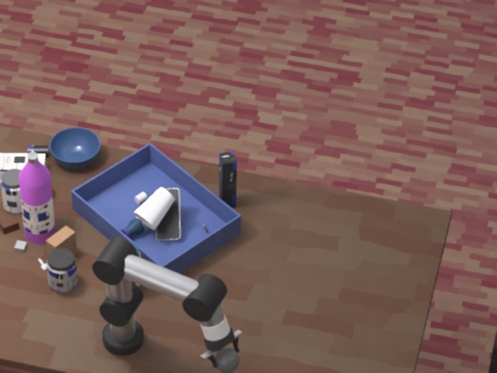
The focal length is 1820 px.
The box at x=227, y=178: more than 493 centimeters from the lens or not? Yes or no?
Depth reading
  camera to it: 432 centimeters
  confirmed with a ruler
no
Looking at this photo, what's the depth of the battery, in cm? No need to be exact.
449 centimeters
